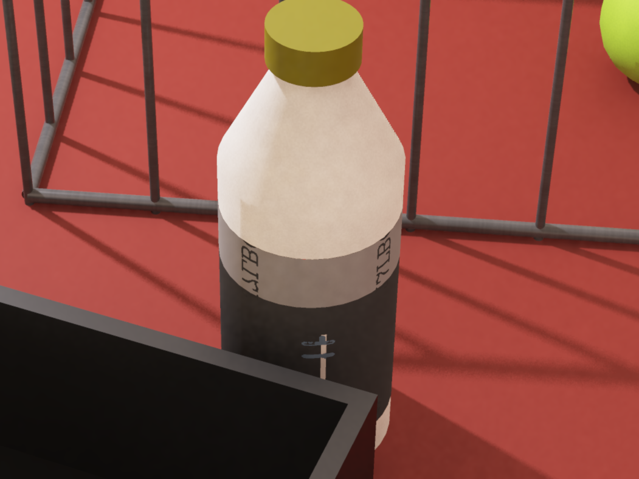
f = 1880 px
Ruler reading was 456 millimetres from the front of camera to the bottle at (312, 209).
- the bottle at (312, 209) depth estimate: 456 millimetres
